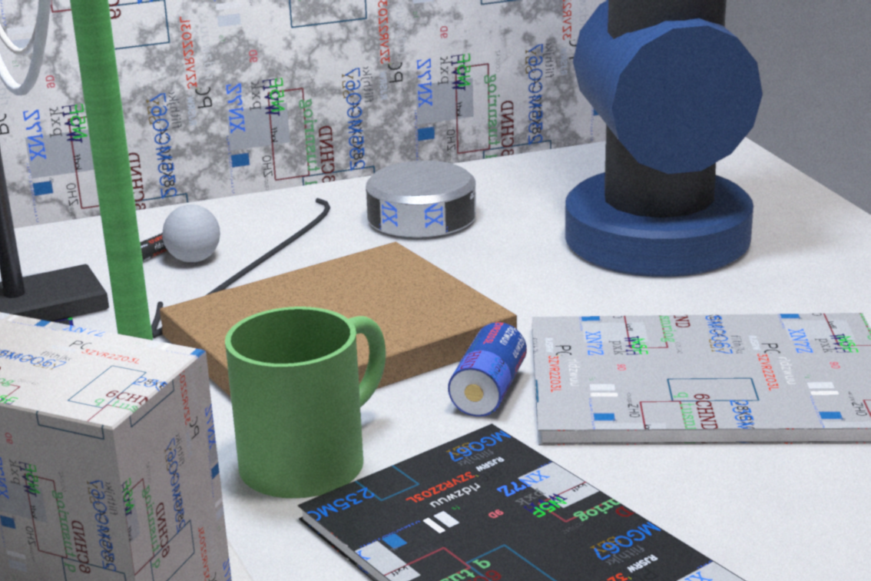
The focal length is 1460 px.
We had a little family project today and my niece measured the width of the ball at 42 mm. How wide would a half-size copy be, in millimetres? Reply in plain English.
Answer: Going by the figure you gave, it's 21 mm.
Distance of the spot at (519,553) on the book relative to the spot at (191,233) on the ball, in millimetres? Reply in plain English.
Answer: As the crow flies, the spot at (191,233) on the ball to the spot at (519,553) on the book is 435 mm.
